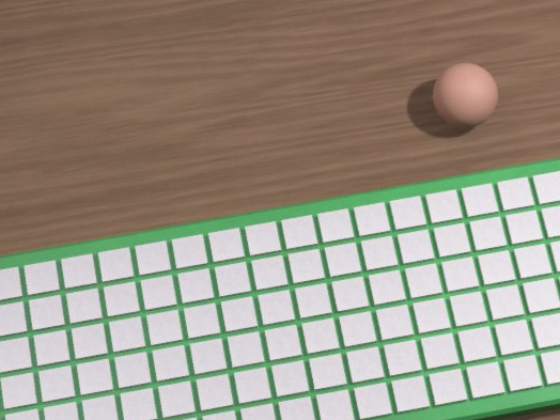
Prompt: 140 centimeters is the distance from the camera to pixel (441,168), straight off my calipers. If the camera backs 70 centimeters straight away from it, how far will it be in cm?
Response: That would be 210 centimeters.

